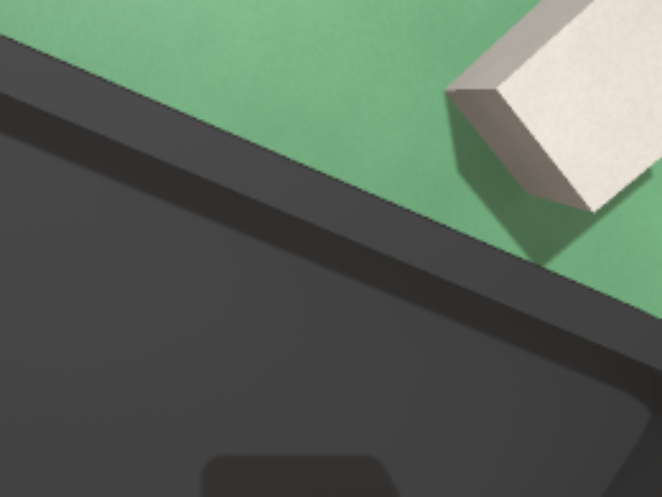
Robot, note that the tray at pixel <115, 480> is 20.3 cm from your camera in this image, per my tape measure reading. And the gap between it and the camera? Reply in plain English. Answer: The tray at pixel <115, 480> has a depth from the camera of 20.3 cm.
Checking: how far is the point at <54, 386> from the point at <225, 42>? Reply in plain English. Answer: The point at <54, 386> and the point at <225, 42> are 9.9 cm apart.
